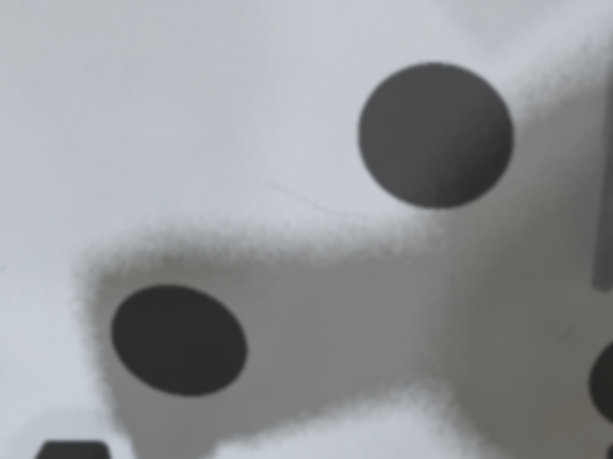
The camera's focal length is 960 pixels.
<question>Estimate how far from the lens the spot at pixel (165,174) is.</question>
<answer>13.1 centimeters</answer>
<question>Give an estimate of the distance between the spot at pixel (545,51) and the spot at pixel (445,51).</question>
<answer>1.2 centimeters</answer>
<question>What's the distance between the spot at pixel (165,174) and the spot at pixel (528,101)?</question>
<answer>4.8 centimeters</answer>
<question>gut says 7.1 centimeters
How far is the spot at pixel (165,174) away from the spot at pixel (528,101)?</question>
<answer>4.8 centimeters</answer>
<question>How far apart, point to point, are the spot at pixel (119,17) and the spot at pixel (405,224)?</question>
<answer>4.3 centimeters</answer>
